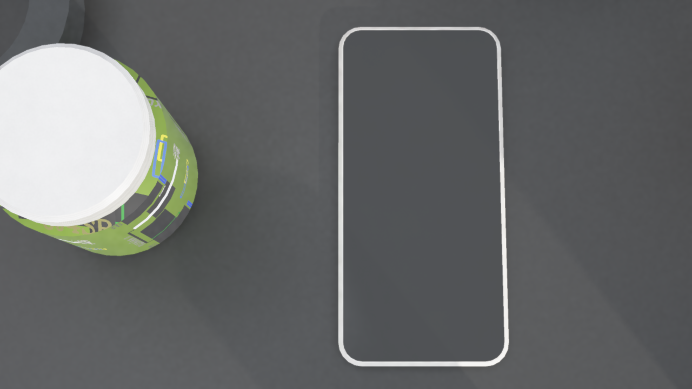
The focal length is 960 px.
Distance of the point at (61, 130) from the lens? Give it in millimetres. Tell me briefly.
Approximately 332 mm.
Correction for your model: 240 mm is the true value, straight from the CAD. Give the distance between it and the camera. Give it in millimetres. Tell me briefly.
Depth: 240 mm.
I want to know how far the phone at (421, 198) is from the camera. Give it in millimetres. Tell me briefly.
304 mm.
